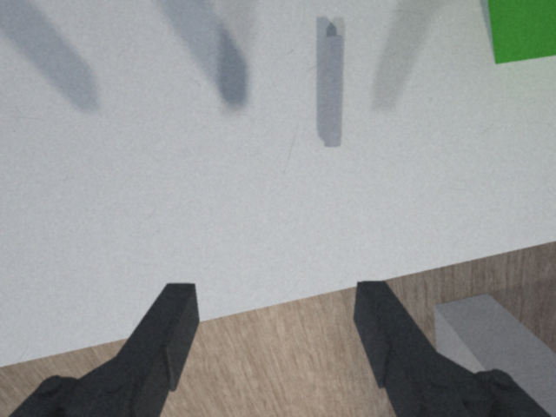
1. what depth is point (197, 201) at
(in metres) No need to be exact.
0.17 m
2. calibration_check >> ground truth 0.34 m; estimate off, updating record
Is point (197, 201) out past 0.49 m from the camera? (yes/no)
no
